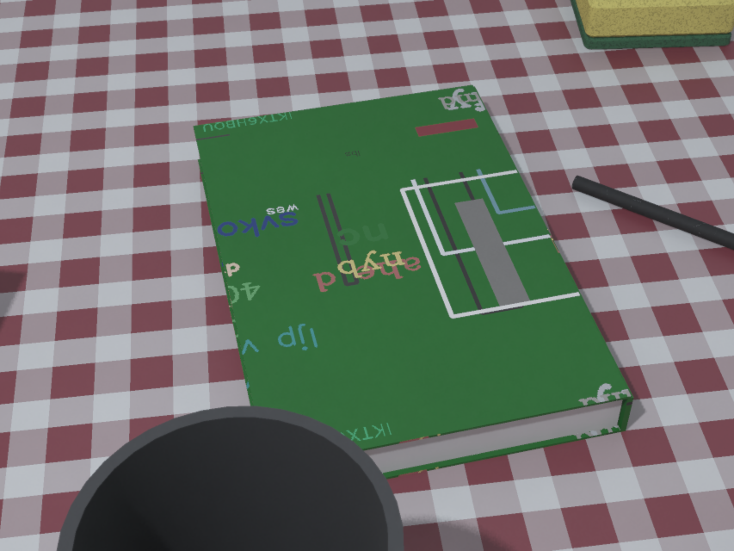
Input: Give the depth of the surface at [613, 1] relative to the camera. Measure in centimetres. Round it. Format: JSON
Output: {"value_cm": 52}
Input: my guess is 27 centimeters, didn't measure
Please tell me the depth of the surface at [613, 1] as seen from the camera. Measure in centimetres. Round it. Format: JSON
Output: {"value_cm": 52}
